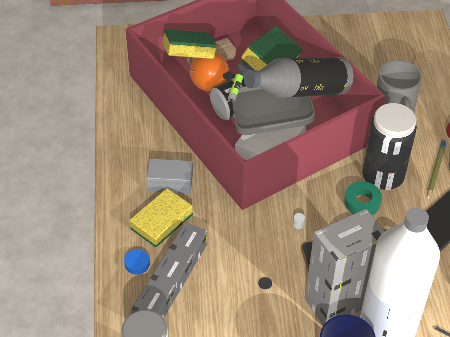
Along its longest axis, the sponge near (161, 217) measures 0.3 feet.
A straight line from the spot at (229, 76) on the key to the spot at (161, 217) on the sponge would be 1.1 feet long.
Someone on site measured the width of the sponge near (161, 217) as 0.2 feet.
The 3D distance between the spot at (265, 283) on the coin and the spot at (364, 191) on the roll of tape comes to 0.8 feet.
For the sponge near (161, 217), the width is 0.2 feet.
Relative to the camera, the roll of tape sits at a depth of 5.1 feet.
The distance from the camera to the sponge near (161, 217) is 4.9 feet.
